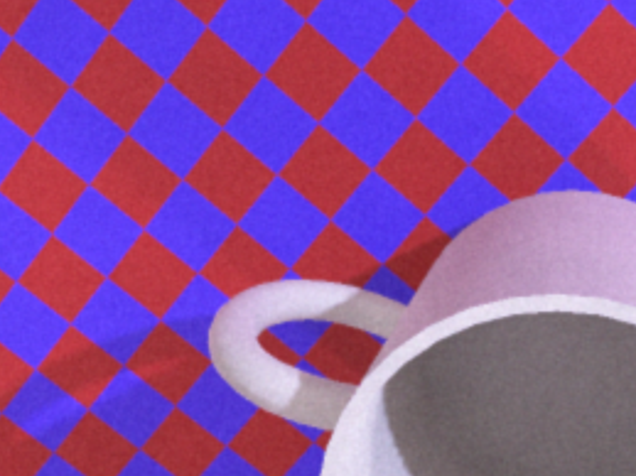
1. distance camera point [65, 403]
13.4 inches
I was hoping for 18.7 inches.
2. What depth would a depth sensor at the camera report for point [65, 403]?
13.4 inches
